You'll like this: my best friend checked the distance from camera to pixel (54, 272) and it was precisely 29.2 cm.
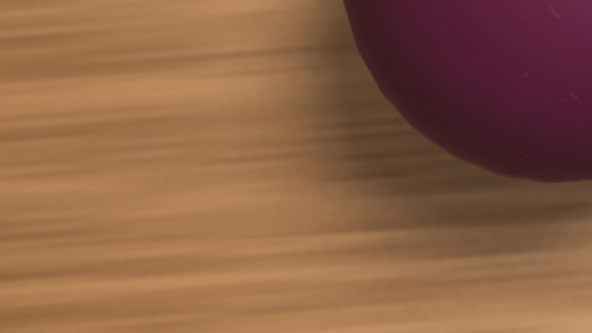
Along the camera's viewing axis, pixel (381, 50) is 25.3 cm out.
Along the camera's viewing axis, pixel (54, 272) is 29.2 cm out.
